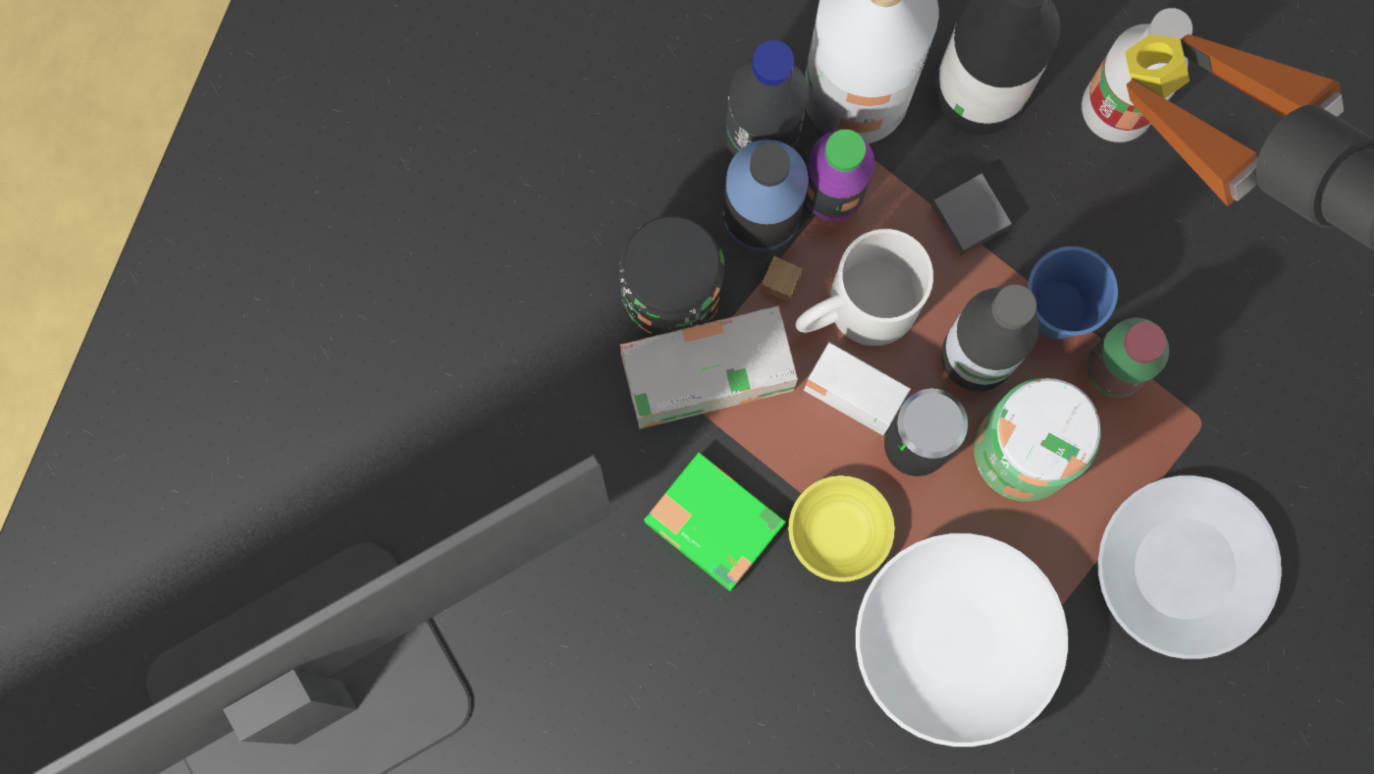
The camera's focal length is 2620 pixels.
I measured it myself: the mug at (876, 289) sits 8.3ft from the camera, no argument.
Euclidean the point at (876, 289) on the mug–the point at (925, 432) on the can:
0.7ft.
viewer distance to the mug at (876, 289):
8.3ft.
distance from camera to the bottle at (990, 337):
7.6ft.
